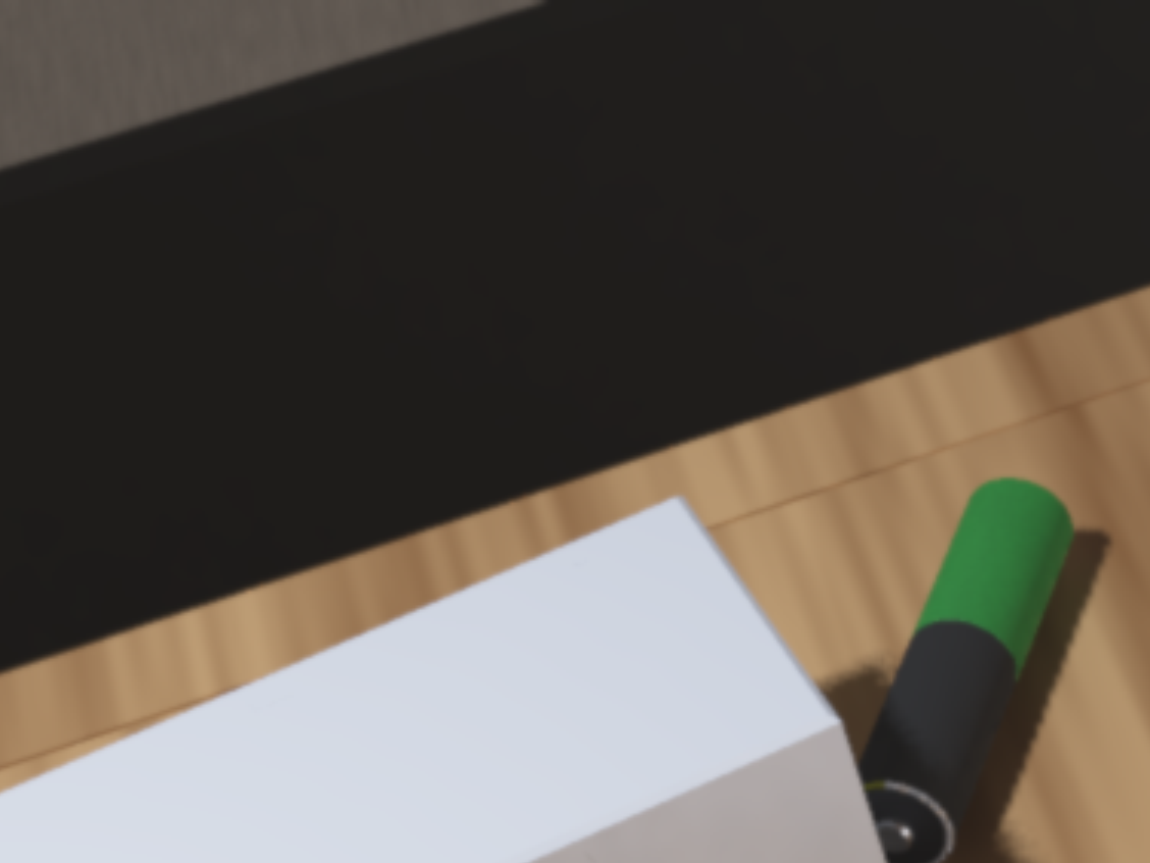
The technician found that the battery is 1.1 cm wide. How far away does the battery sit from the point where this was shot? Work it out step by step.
Actual span = 1.1 cm, as given
Endpoints: (906, 652), (1011, 694)
Span in pixels = sqrt((1011 - 906)^2 + (694 - 652)^2) = 113 px
Focal length: about 5110 px
Depth = focal length * actual span / span in pixels = 5110 * 1.1 / 113 = 49.7 cm
